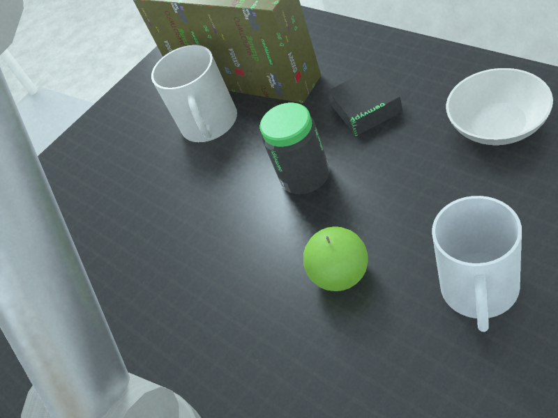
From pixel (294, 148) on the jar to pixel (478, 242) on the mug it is 23.4 cm.
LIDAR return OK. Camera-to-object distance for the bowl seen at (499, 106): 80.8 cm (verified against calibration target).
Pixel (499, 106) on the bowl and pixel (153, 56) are 59.9 cm apart.
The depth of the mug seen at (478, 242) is 67.3 cm.
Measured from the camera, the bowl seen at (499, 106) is 80.8 cm away.
